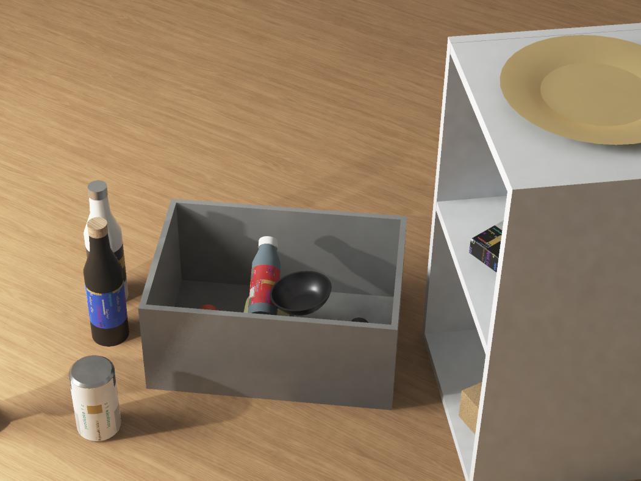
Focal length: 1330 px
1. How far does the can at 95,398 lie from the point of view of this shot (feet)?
Depth: 6.3 feet.
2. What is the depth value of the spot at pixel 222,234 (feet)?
I'd estimate 7.1 feet.
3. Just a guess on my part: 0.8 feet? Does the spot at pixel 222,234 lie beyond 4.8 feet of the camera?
yes
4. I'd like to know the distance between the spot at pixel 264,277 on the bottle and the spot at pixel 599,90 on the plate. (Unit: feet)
Around 2 feet, point to point.
